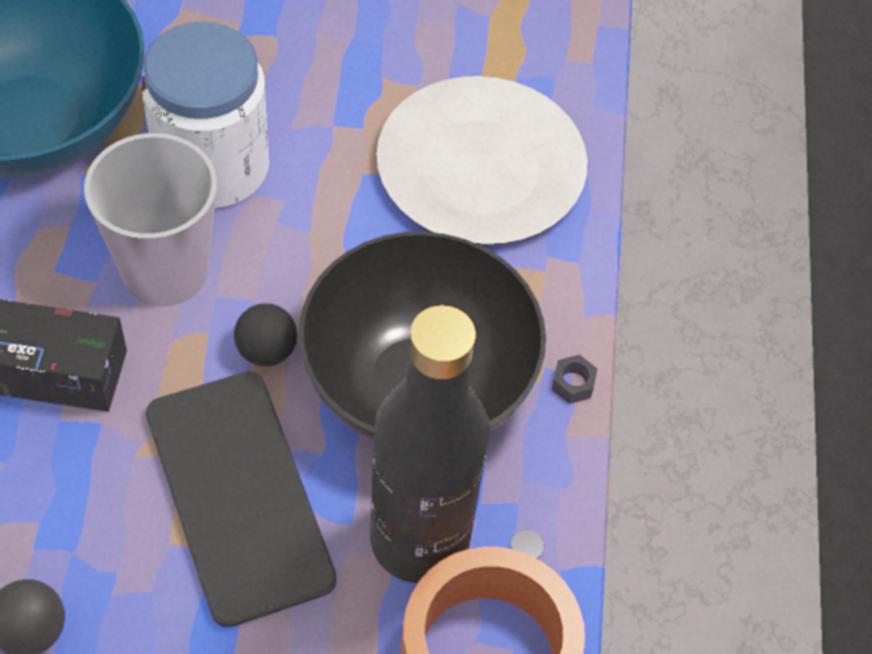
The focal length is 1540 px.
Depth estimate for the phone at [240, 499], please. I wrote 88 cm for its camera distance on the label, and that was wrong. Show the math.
Actual size ≈ 7.5 cm
Endpoints: (179, 517), (300, 477)
Size in pixels = sqrt((300 - 179)^2 + (517 - 477)^2) = 127 px
Depth = focal length * actual size / size in pixels = 1540 * 7.5 / 127 = 90.9 cm
